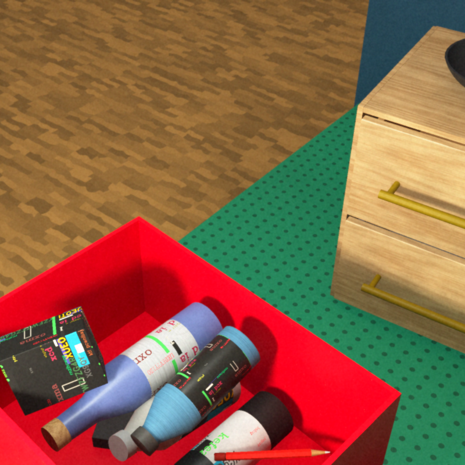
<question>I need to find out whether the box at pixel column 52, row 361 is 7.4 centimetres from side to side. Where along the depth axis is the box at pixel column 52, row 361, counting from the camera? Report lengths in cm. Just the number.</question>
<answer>79</answer>
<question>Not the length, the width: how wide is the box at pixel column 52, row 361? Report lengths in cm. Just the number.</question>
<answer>9.8</answer>
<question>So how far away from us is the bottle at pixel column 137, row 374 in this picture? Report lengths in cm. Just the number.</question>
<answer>83.5</answer>
